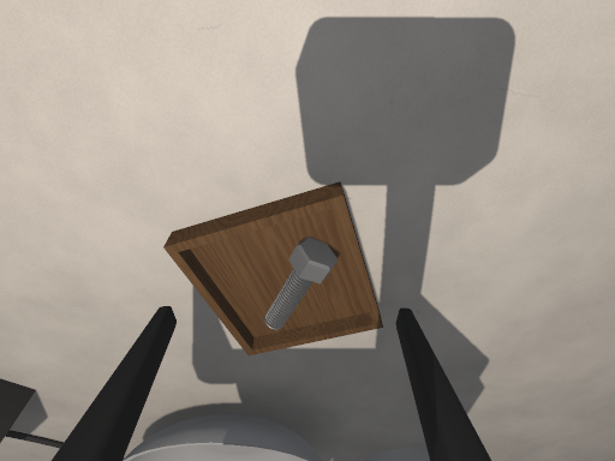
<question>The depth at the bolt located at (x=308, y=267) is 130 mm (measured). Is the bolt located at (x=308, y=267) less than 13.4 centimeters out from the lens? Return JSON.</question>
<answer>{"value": true}</answer>
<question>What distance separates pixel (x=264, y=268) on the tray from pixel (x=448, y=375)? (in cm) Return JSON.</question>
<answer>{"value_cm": 15.9}</answer>
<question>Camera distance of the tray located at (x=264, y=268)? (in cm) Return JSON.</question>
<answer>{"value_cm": 15.4}</answer>
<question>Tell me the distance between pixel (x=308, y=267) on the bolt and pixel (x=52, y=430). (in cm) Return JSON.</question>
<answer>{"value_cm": 28.9}</answer>
